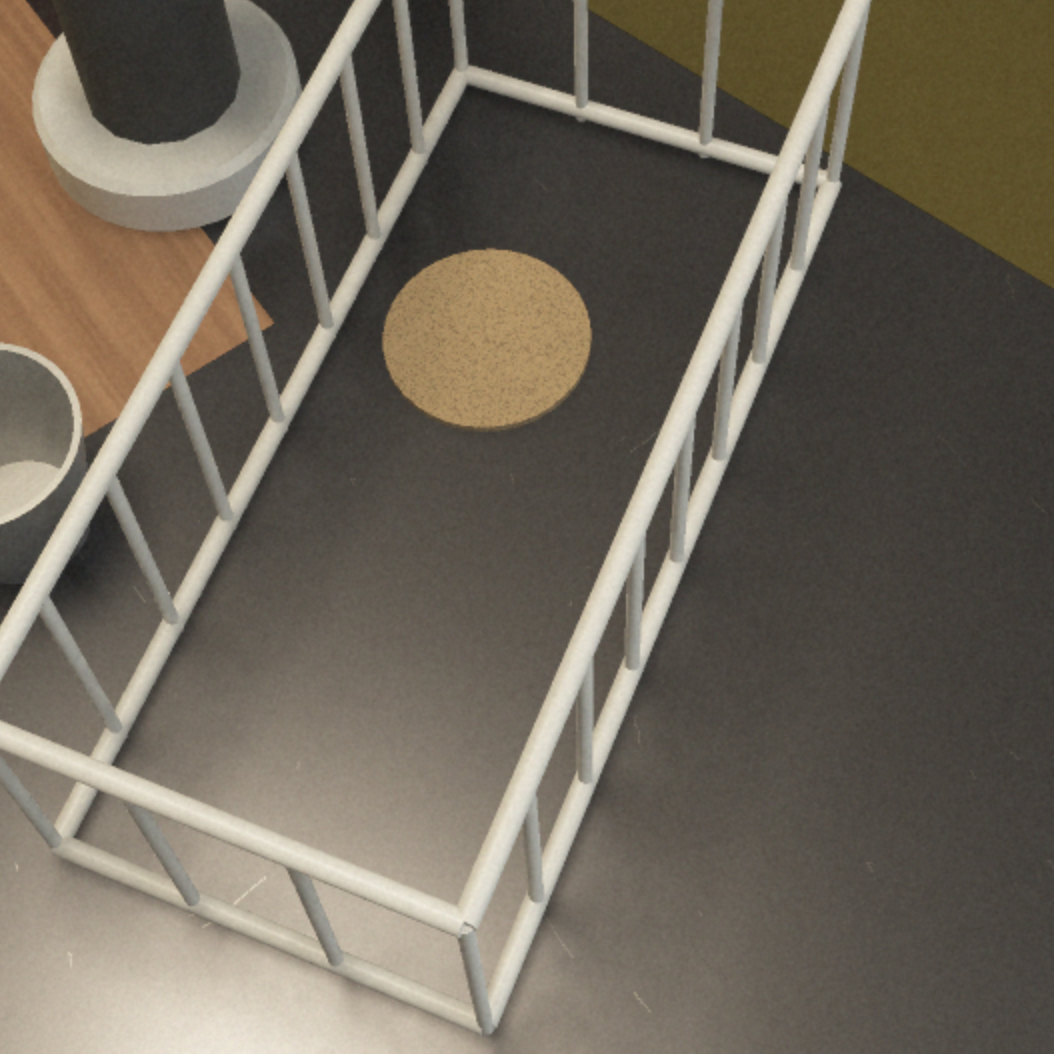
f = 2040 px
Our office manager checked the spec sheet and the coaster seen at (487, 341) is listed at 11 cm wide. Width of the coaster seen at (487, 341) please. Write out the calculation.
Actual span = 11.0 cm (your figure)
No estimate is needed, so the answer is 11.0 cm.
